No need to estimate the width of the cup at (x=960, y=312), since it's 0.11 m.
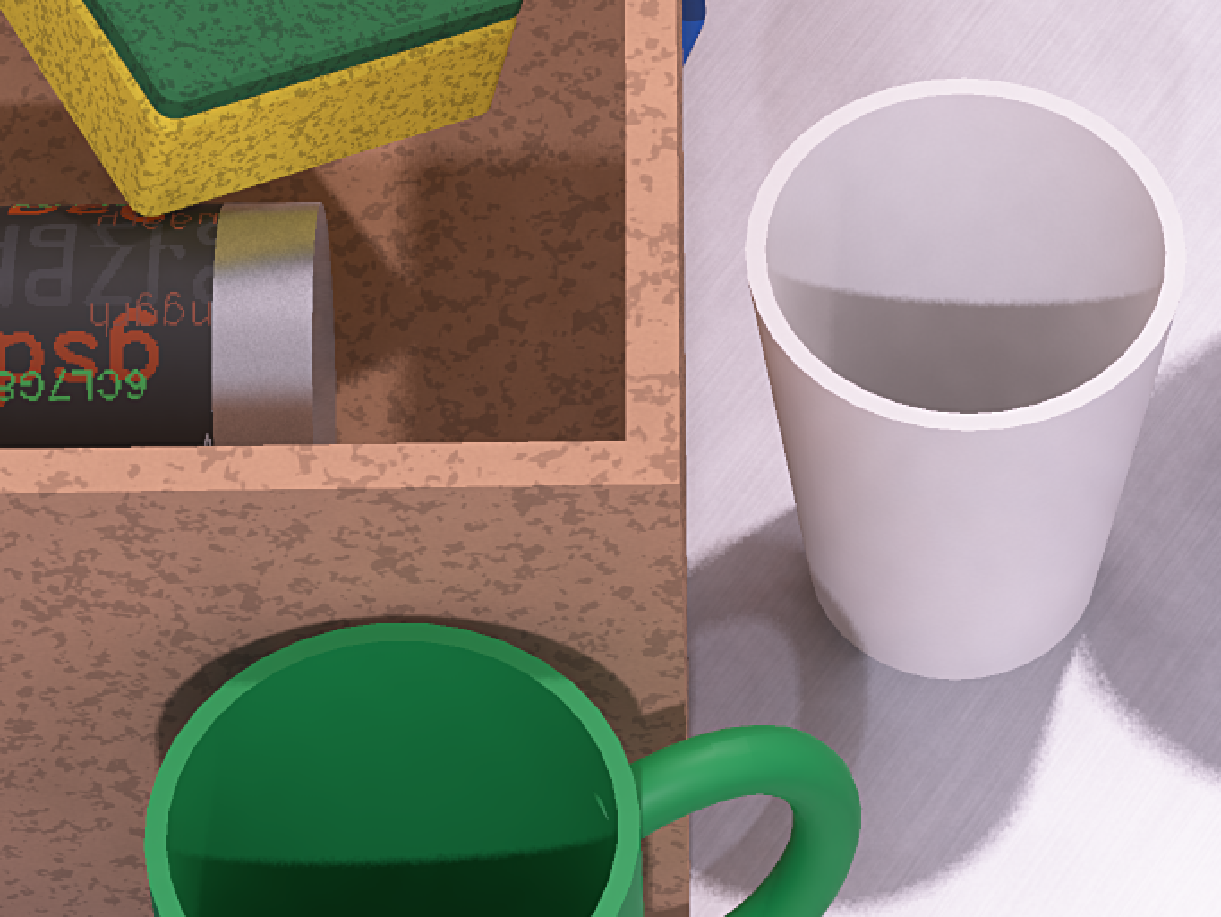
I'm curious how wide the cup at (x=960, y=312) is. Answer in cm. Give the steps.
Physical span ≈ 11.0 cm, as given
There's nothing to calculate: the width is 11.0 cm.
